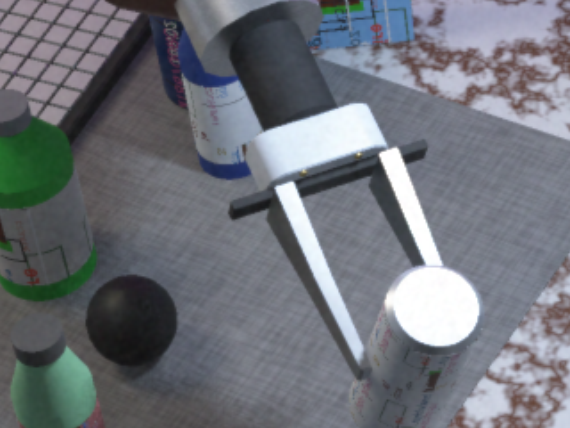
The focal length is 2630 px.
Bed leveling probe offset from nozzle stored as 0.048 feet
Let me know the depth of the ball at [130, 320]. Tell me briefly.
The ball at [130, 320] is at a depth of 5.4 feet.
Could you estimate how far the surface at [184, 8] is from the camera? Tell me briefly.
The range from the camera to the surface at [184, 8] is 5 feet.
